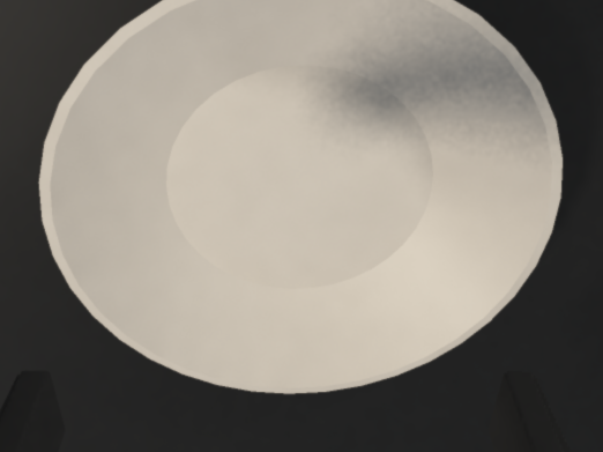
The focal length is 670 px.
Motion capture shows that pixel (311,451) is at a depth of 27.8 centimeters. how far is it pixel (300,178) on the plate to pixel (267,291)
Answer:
4.4 centimeters.
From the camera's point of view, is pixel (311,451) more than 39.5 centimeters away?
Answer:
No.
